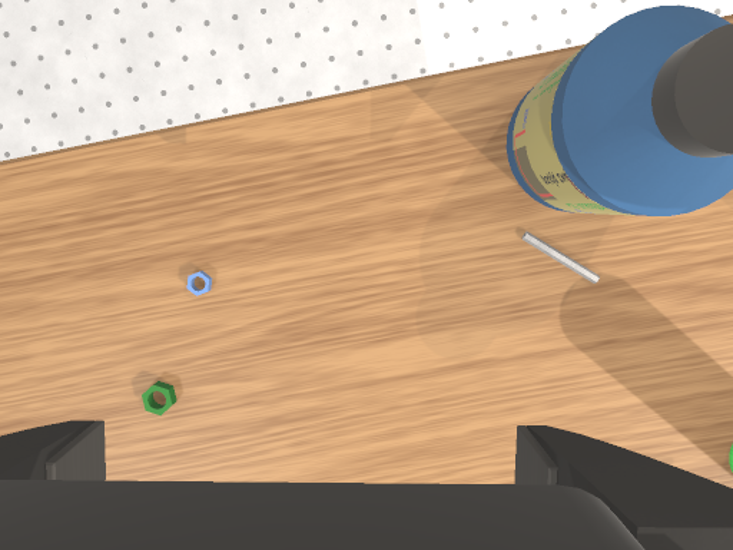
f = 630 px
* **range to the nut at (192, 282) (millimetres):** 283
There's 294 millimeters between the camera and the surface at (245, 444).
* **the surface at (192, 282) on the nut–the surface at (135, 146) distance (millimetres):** 66
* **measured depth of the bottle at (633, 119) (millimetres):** 167
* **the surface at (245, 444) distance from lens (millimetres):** 294
